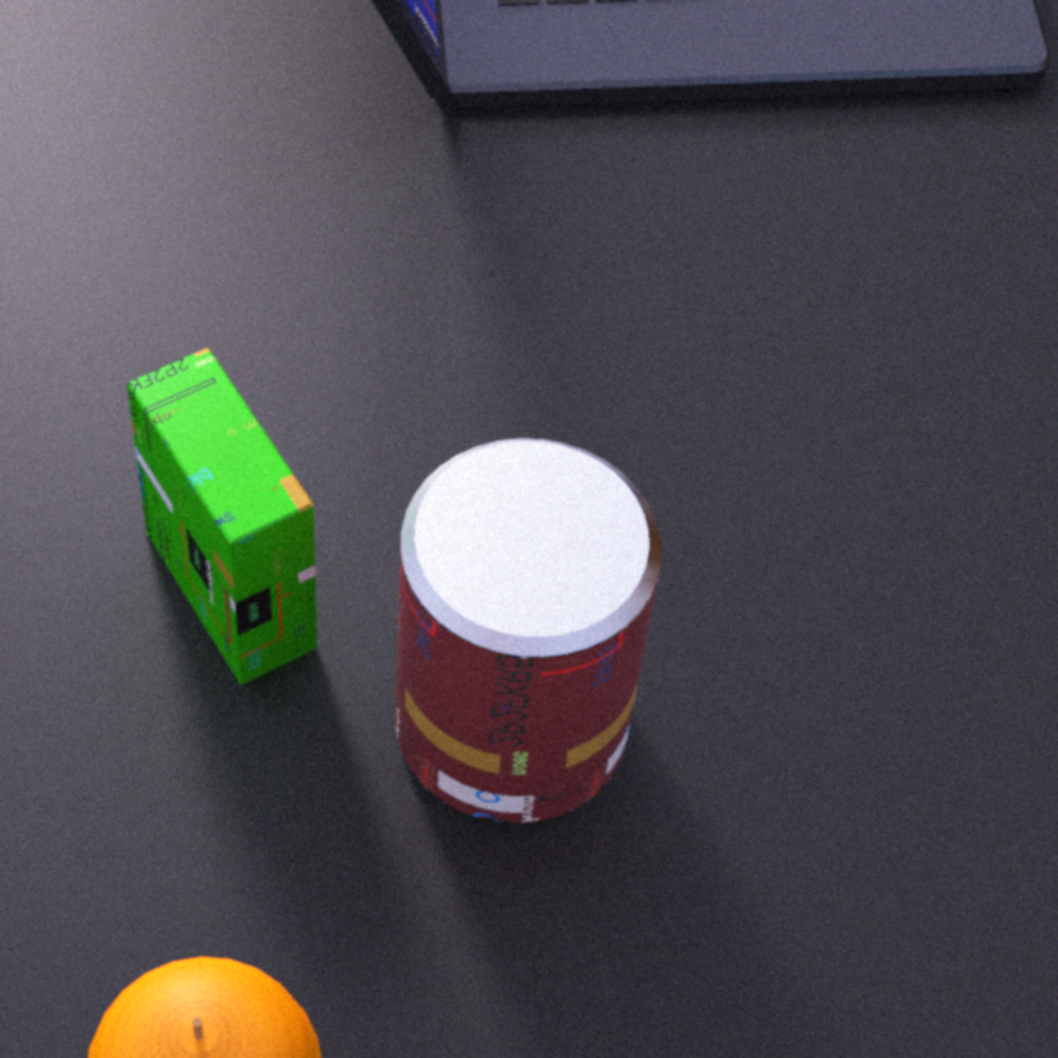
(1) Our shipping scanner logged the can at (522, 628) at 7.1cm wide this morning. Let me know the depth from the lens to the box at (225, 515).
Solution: 71.8cm
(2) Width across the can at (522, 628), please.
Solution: 7.1cm
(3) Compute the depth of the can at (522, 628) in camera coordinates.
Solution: 66.6cm
